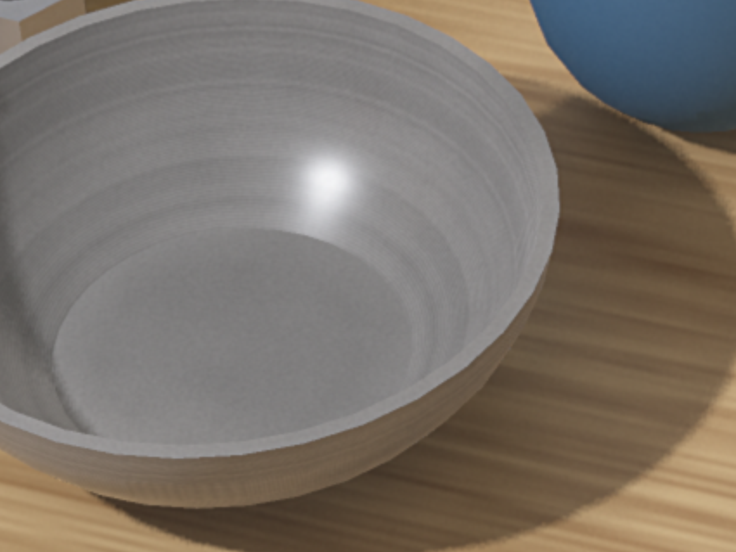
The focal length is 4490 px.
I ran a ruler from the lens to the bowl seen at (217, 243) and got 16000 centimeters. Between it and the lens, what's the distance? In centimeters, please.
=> Roughly 83 centimeters. The 16000 centimeters figure must have the wrong number or unit.
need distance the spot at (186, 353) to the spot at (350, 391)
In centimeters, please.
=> 3 centimeters
